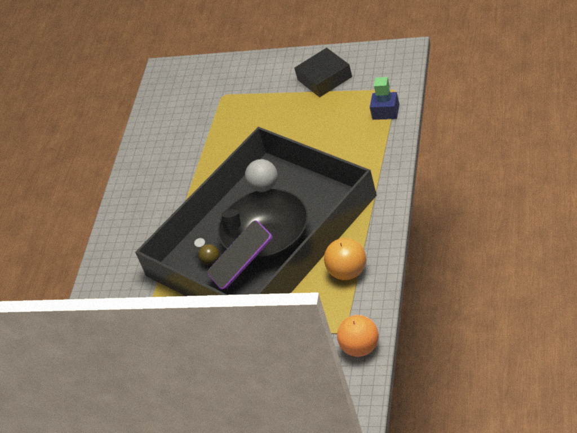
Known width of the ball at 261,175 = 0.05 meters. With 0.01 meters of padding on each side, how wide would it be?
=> That comes to 0.07 meters.
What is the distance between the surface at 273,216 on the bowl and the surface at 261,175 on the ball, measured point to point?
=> 0.08 meters
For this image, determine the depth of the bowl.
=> 2.03 meters.
